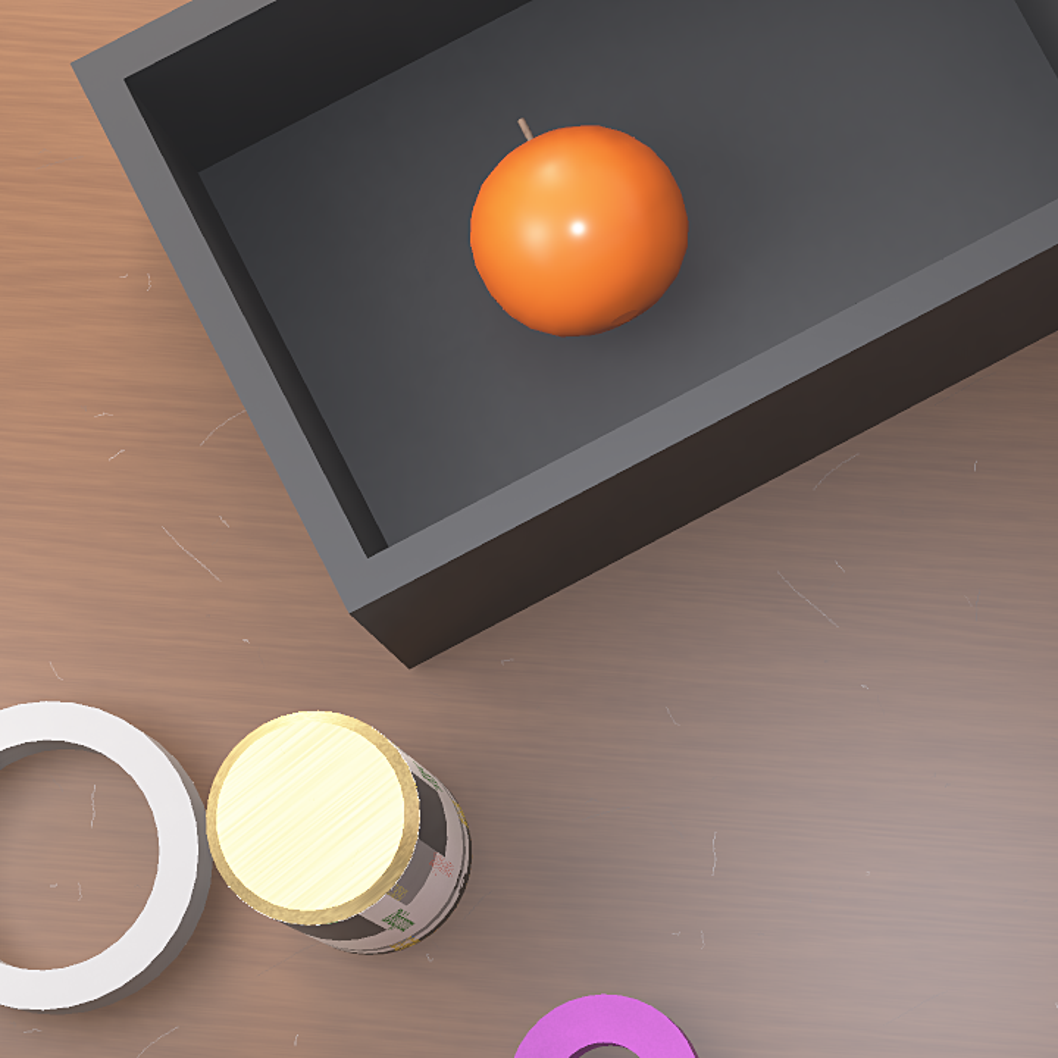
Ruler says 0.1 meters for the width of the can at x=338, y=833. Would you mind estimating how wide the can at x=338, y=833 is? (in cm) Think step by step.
Actual size ≈ 10.0 cm (your figure)
So the width is 10.0 cm.
